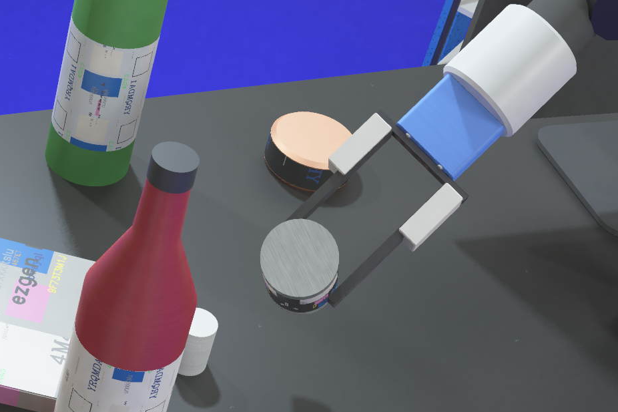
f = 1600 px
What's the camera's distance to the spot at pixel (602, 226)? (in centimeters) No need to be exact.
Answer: 157 cm
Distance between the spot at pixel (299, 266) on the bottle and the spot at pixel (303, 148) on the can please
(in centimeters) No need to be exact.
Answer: 37 cm
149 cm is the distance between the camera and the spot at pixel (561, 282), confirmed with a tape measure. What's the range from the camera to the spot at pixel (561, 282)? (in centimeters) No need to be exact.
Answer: 149 cm
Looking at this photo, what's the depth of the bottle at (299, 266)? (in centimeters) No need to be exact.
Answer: 113 cm
